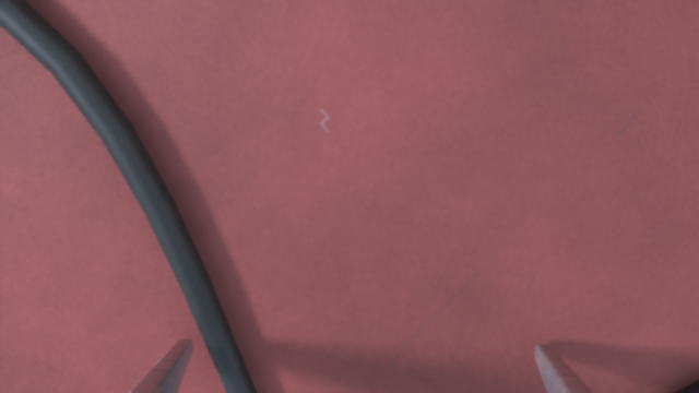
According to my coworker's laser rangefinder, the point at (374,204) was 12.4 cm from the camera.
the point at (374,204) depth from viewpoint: 12.4 cm
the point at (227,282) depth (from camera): 13.3 cm
